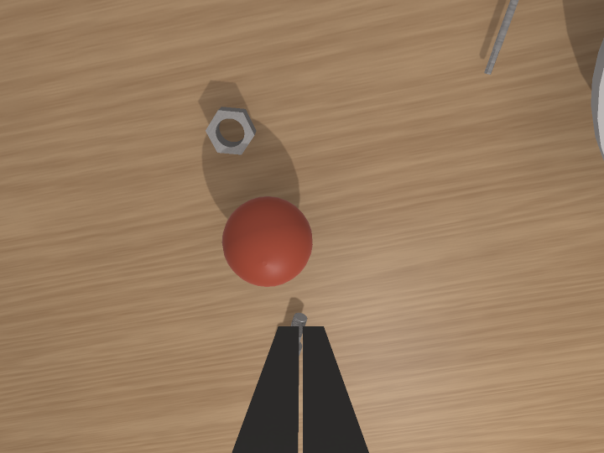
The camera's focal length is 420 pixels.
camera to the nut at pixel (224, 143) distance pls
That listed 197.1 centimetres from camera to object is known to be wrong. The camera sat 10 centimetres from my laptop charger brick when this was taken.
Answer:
19.8 centimetres
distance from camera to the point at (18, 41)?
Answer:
18.5 centimetres
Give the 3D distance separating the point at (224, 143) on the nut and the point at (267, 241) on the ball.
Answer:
5.3 centimetres
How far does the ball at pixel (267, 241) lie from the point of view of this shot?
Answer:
18.1 centimetres
